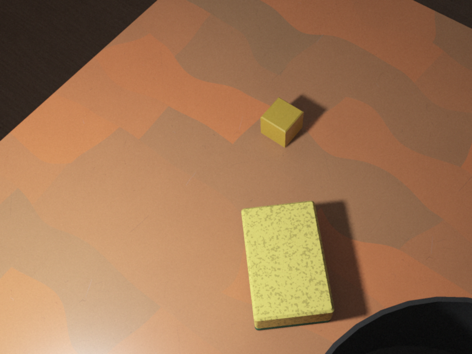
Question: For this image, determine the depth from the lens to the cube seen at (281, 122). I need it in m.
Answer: 0.506 meters

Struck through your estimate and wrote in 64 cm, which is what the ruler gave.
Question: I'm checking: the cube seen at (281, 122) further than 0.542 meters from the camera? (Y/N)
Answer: Y

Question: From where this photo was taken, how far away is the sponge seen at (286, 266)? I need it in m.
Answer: 0.554 meters

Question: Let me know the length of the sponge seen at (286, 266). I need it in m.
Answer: 0.121 meters

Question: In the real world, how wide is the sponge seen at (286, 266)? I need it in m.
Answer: 0.075 meters

